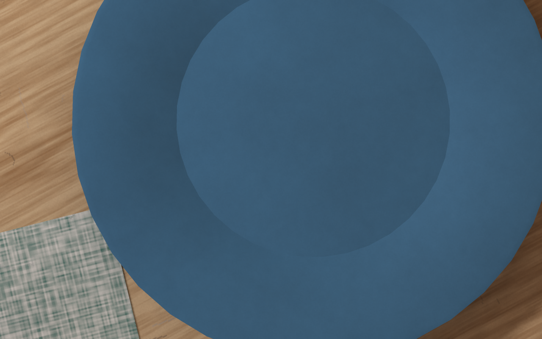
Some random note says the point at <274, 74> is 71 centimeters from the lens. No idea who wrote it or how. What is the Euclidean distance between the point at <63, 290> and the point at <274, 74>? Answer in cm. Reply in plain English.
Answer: Somewhere around 15.1 centimetres.
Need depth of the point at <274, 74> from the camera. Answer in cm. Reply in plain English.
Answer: About 73.8 centimetres from the camera.
